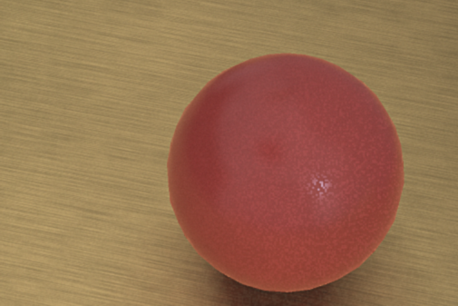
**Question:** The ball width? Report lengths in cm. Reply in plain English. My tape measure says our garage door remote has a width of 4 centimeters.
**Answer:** Approximately 6.4 cm.

